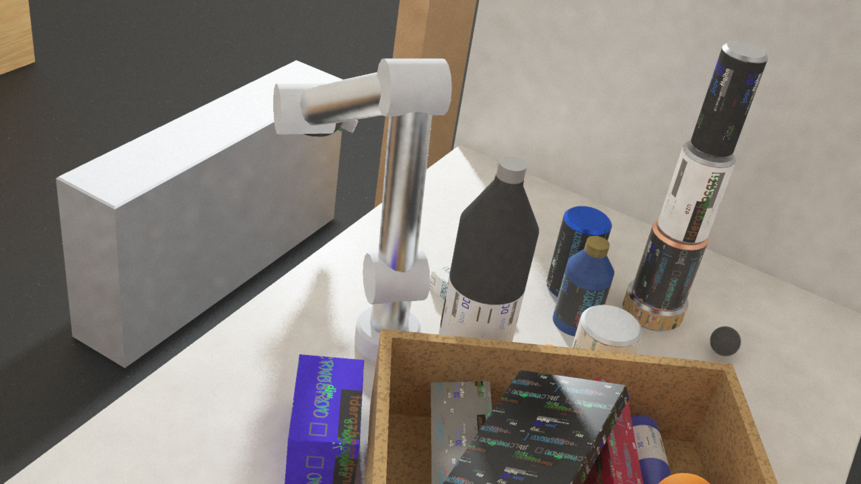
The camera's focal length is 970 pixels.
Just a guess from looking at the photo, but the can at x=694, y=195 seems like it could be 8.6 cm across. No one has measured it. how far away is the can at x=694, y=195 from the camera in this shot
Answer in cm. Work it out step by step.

True size ~ 6.4 cm
Endpoints: (670, 185), (720, 202)
Apparent size = sqrt((720 - 670)**2 + (202 - 185)**2) = 53 px
Distance from the camera = focal length * true size / apparent size = 970 * 6.4 / 53 = 117.1 cm
